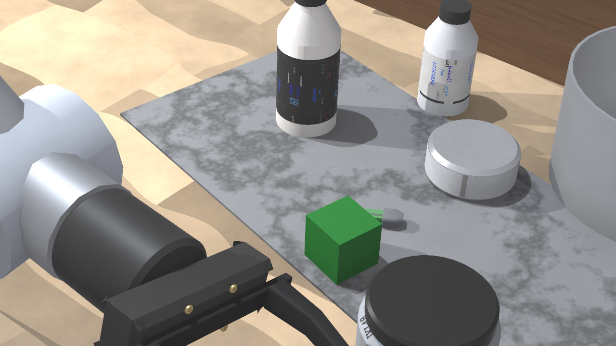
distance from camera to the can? Approx. 880mm.
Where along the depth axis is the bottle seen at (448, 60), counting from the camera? Approx. 953mm.
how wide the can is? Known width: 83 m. It looks closer to 83mm, so I'd double-check that 83 m.
